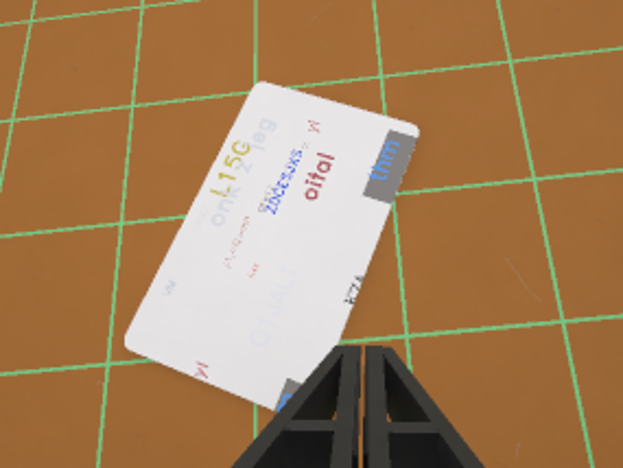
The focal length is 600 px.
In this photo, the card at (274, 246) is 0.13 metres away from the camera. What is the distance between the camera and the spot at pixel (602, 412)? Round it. Along the camera's viewing axis, the spot at pixel (602, 412) is 0.11 metres out.
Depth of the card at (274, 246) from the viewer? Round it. The distance between the lens and the card at (274, 246) is 0.13 metres.
